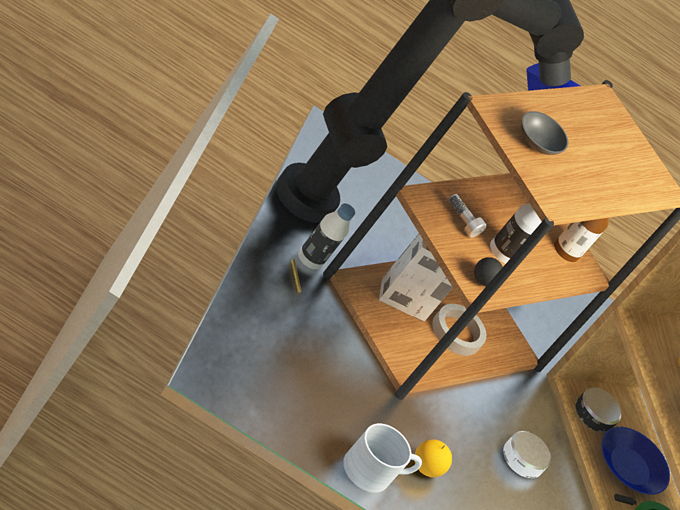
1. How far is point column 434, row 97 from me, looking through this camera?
6.08 m
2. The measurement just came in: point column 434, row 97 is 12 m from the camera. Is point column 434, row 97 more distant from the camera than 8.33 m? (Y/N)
Y
